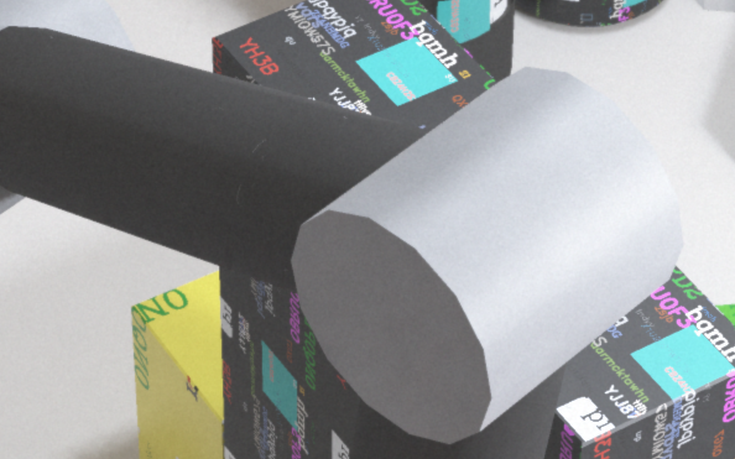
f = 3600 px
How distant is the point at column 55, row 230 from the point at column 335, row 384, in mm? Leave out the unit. 329
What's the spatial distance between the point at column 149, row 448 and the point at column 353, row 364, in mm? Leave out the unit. 467
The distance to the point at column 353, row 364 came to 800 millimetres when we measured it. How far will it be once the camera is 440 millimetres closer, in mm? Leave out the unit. 360
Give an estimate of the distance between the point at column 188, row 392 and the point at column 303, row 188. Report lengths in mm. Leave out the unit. 381
